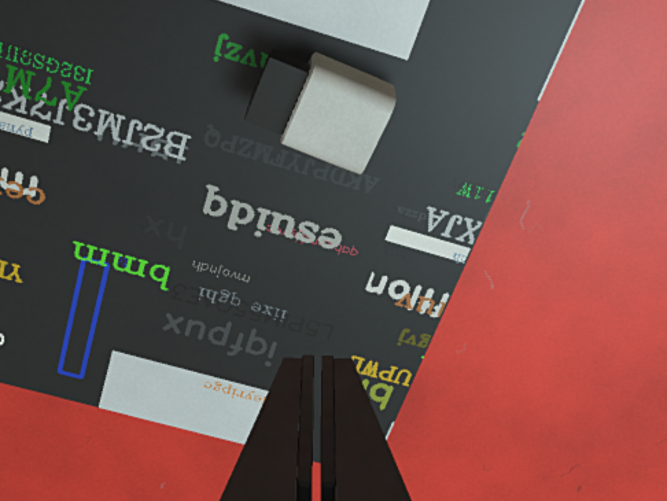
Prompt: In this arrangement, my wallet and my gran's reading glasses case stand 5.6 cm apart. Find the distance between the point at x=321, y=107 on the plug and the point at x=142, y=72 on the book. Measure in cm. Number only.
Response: 5.1

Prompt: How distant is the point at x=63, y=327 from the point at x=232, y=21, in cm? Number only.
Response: 11

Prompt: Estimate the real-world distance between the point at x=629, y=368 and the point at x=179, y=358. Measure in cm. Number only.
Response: 14.4

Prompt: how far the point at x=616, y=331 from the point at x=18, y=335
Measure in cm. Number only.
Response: 18.7

